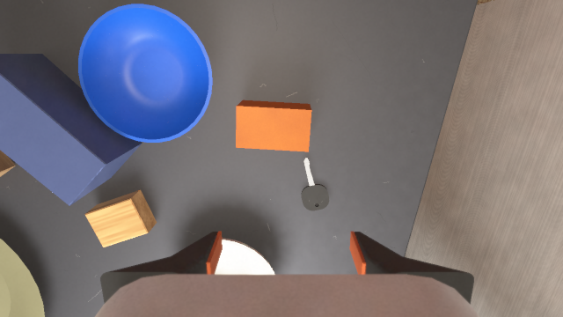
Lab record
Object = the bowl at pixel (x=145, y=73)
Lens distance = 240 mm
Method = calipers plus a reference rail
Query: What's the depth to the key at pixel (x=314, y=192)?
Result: 261 mm
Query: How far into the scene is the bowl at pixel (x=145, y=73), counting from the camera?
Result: 240 mm
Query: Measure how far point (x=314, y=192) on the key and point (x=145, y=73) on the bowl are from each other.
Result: 145 mm
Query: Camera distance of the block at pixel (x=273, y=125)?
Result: 221 mm
